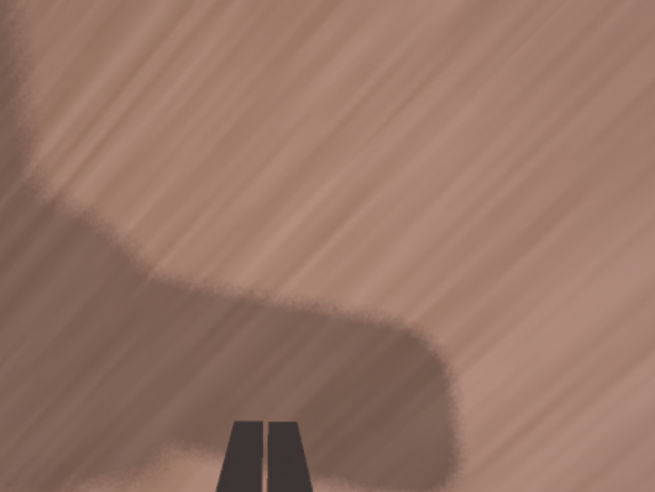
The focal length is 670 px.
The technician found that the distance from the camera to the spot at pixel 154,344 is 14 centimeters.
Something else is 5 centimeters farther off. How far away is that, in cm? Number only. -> 19
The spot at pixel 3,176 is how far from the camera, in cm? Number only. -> 15
